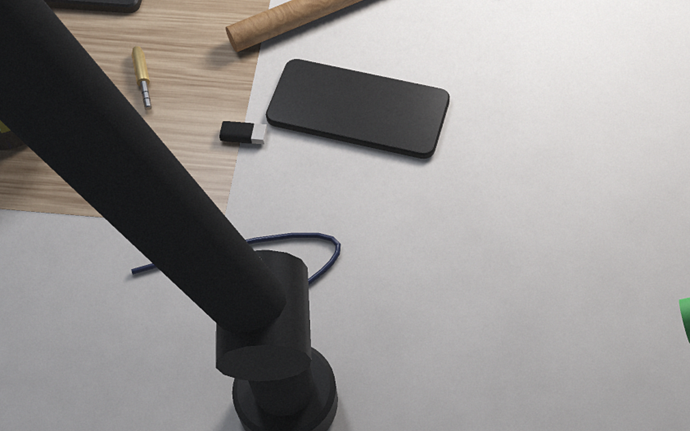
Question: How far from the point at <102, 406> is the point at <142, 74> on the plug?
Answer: Approximately 30.3 centimetres

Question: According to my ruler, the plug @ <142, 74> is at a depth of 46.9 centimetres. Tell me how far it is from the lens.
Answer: 46.9 centimetres

